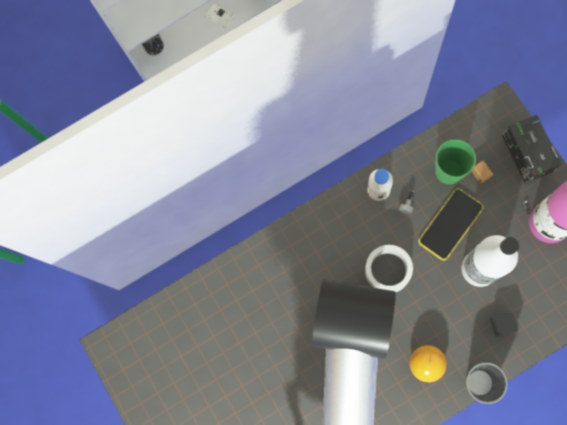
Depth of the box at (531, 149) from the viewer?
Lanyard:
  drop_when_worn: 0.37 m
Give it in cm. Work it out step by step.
True span ≈ 12.4 cm
Opposite edges: (518, 122), (544, 176)
Span in the image = √((544 - 518)² + (176 - 122)²) = 60 px
Focal length ≈ 770 px
Depth = focal length × true span / span in the image = 770 × 12.4 / 60 = 159.1 cm
